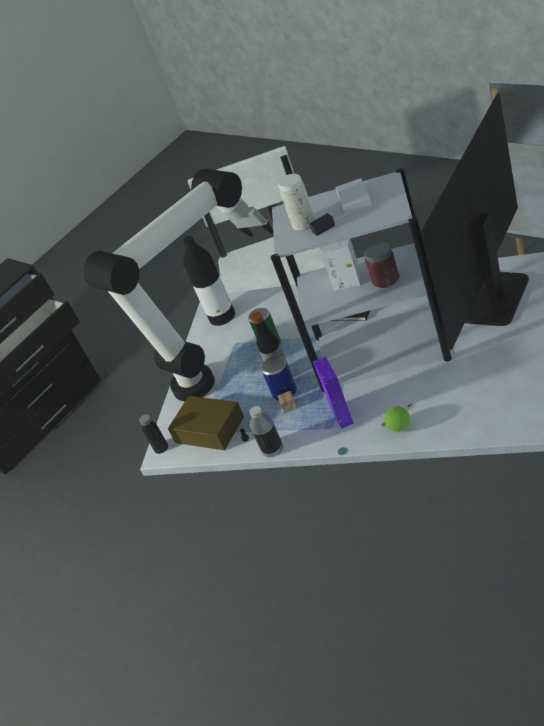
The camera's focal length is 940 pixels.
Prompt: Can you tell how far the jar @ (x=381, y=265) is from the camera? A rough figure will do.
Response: 2.4 m

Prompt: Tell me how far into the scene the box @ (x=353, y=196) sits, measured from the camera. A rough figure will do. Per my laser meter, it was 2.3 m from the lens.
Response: 2.3 m

